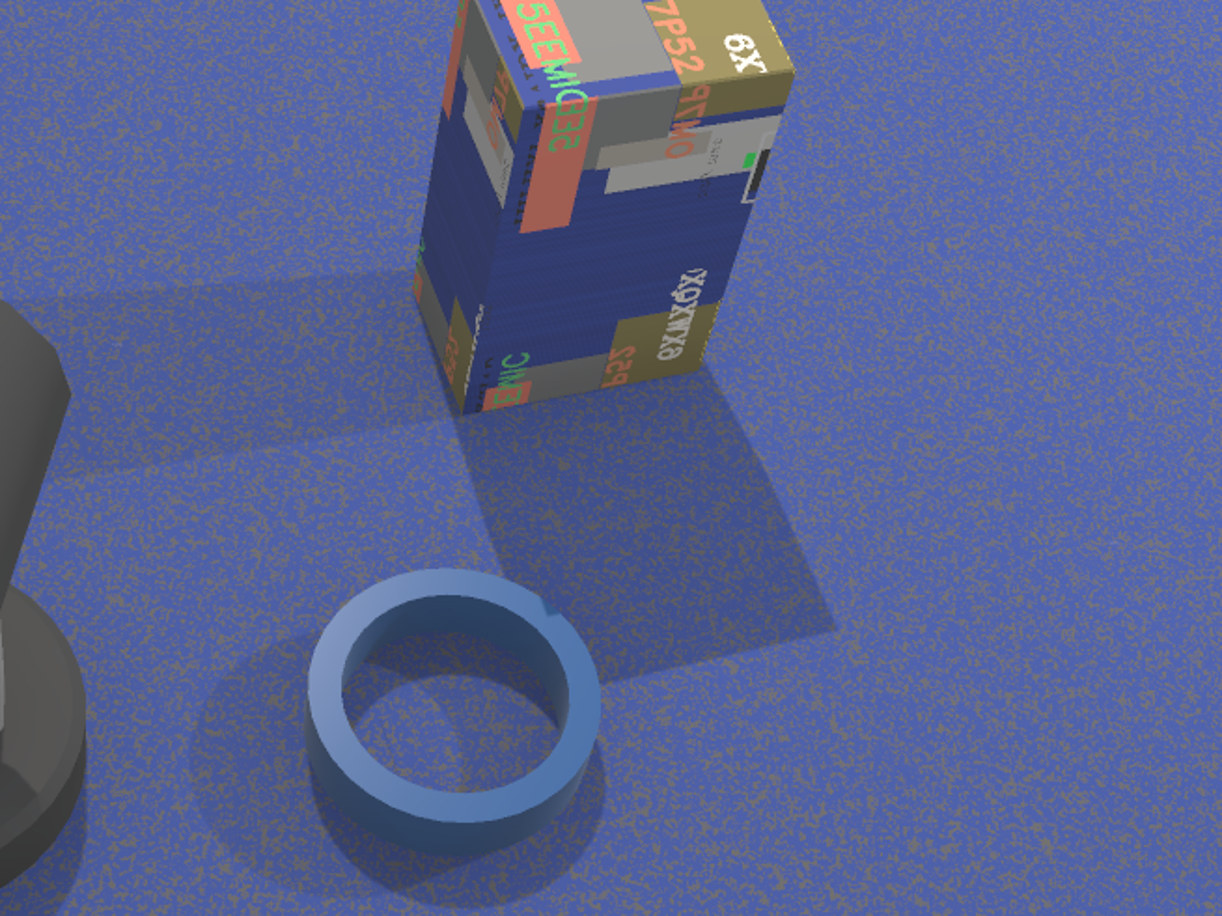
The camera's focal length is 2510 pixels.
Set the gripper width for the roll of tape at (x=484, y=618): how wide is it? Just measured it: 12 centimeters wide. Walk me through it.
Physical size = 12.0 cm, as given
There's nothing to calculate: the width is 12.0 cm.
